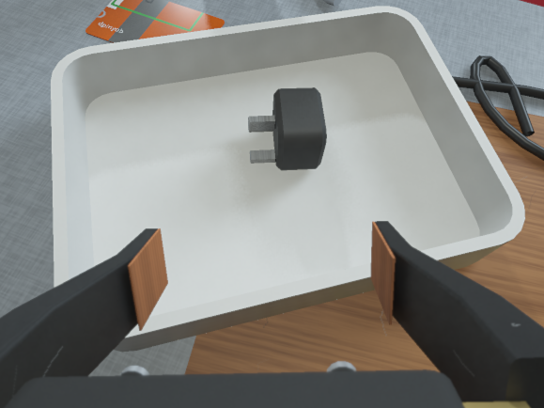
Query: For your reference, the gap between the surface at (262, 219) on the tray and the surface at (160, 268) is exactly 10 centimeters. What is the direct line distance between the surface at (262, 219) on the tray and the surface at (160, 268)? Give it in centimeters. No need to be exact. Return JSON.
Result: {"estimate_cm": 10}
